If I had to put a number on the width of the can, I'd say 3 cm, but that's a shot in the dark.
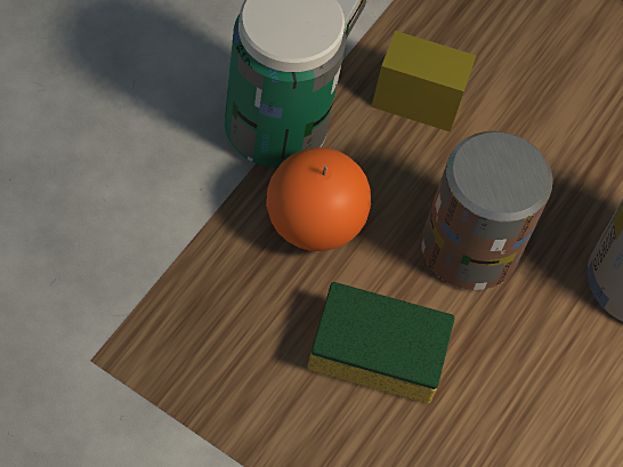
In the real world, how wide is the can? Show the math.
Distance from the camera ≈ 105.2 cm
Endpoints: (438, 188), (531, 232)
Span in pixels = √((531 - 438)² + (232 - 188)²) = 103 px
Focal length ≈ 1510 px
Physical span = distance from the camera × span in pixels / focal length = 105.2 × 103 / 1510 = 7.2 cm
